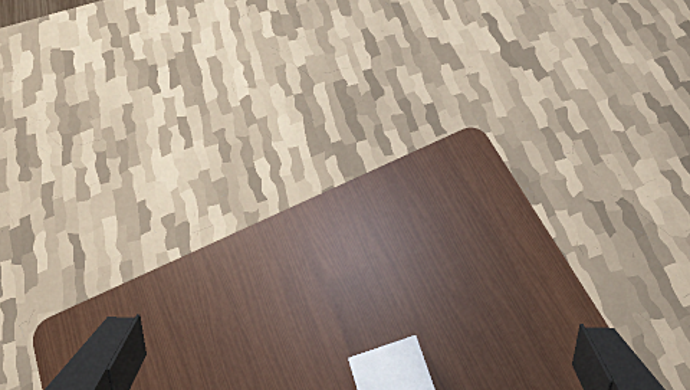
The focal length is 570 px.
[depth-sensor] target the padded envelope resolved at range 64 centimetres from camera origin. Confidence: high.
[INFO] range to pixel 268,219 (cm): 51.5
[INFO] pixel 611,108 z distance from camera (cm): 53.2
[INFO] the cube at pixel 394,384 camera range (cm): 41.6
